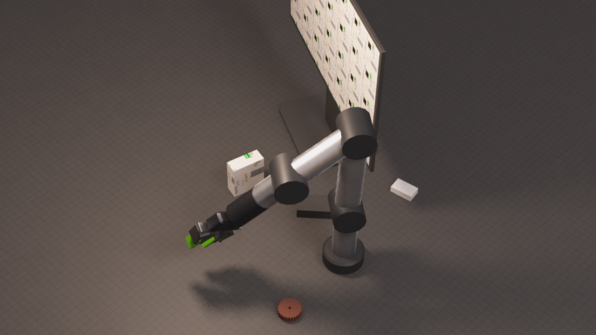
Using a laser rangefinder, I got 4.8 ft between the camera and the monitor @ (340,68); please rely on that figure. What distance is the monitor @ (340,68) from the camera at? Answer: 4.8 ft.
